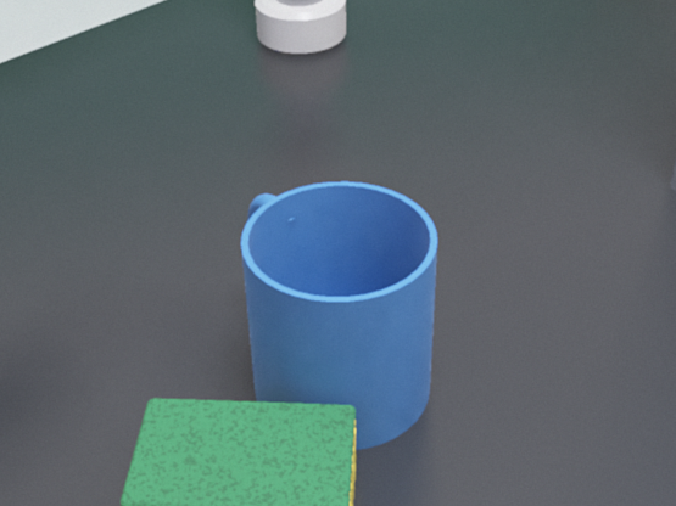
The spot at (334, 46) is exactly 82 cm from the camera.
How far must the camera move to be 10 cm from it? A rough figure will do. 72 cm
